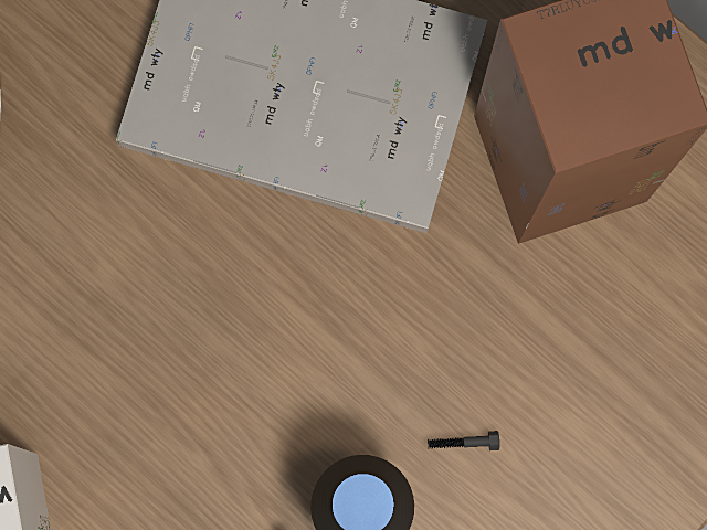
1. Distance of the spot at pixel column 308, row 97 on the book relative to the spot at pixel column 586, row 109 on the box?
9.2 inches
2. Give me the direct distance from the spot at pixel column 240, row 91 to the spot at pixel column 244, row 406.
7 inches
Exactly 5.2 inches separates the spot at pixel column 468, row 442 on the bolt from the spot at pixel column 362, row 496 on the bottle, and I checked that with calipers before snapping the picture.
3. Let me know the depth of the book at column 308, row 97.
42.3 inches
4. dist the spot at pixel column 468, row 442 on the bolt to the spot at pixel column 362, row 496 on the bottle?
5.2 inches
